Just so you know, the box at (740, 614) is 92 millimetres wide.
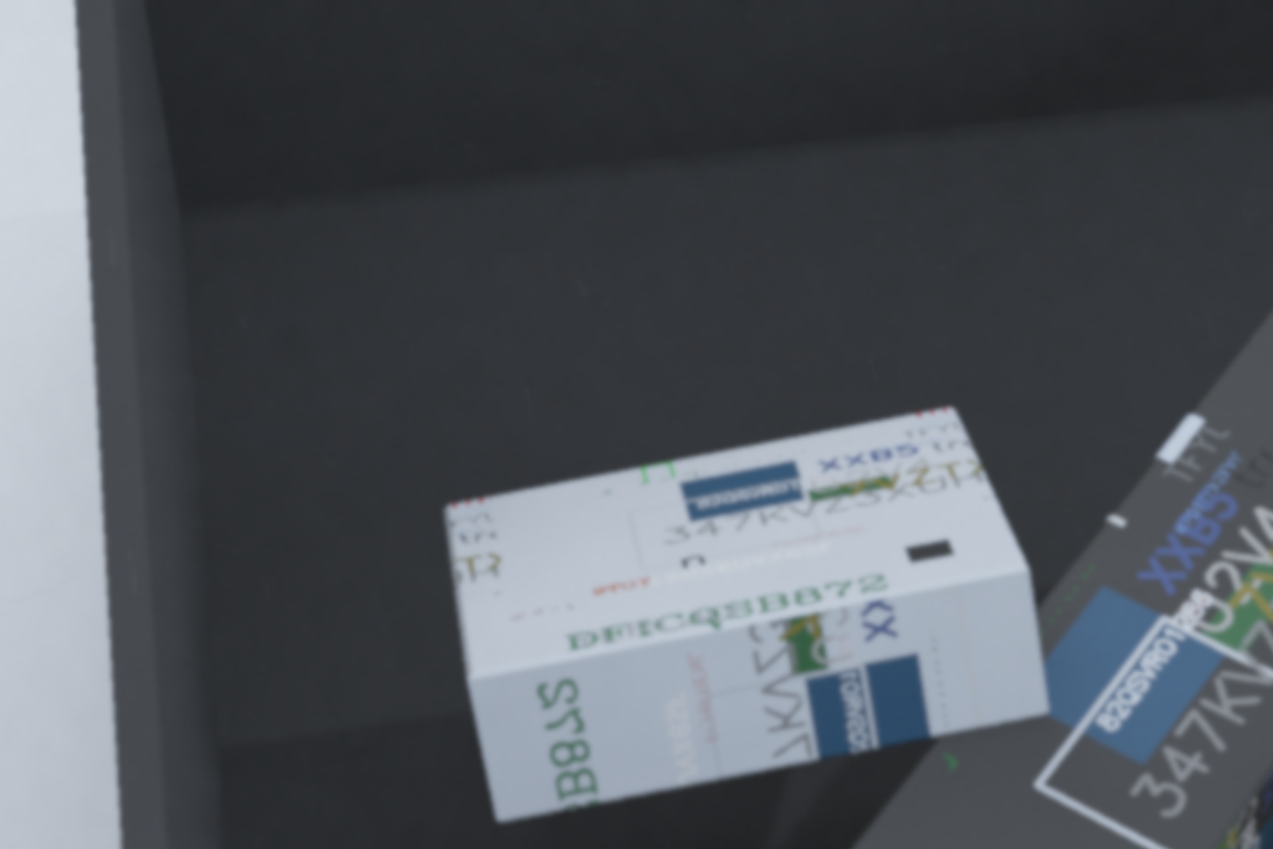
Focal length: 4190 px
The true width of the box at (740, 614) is 92 millimetres.
